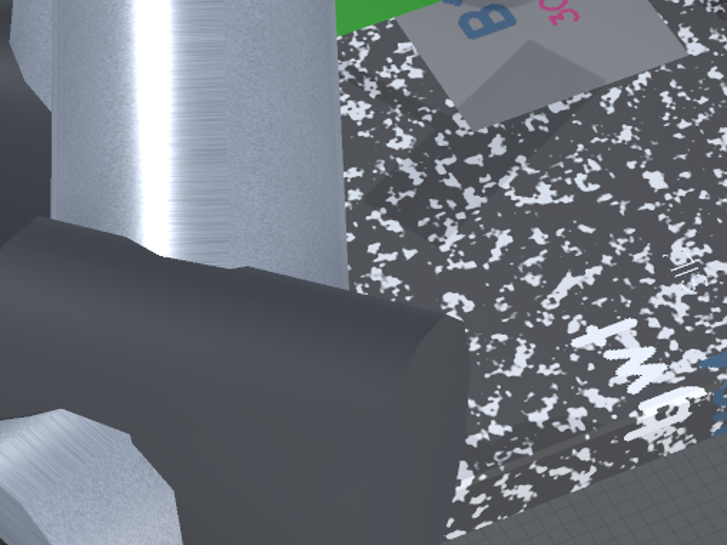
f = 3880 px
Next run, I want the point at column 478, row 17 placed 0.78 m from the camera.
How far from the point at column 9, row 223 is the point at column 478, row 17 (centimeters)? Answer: approximately 30.4 cm
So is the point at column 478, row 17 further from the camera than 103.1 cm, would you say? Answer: yes
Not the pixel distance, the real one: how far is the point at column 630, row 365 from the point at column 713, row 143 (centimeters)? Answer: approximately 11.8 cm
